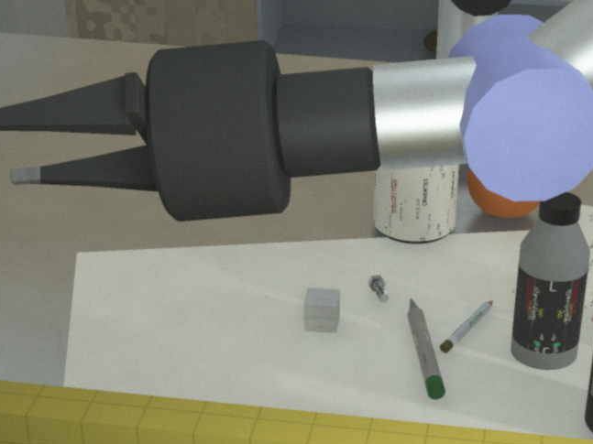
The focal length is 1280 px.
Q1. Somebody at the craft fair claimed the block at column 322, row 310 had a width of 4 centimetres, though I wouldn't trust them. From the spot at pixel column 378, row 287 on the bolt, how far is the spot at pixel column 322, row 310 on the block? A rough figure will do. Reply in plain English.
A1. Around 7 centimetres.

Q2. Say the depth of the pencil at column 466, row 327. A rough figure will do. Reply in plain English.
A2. It's about 101 centimetres away.

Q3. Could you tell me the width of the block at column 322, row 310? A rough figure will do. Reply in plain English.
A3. That'd be about 3 centimetres.

